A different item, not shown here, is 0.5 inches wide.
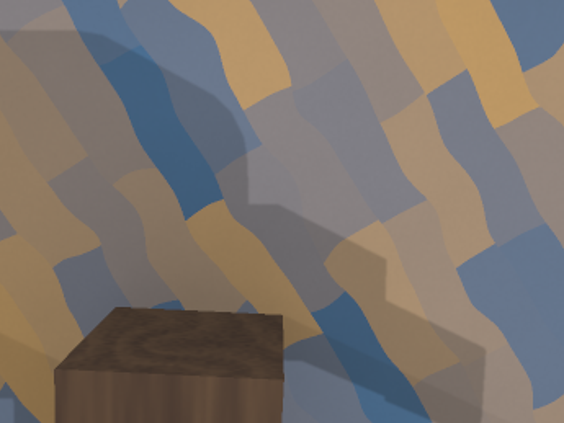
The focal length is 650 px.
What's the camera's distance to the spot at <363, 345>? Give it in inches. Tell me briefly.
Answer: Somewhere near 4.7 inches.
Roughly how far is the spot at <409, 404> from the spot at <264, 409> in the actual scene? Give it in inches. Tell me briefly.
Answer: It comes to 1.8 inches.
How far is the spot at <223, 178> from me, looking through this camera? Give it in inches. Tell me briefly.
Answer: Depth: 4.6 inches.
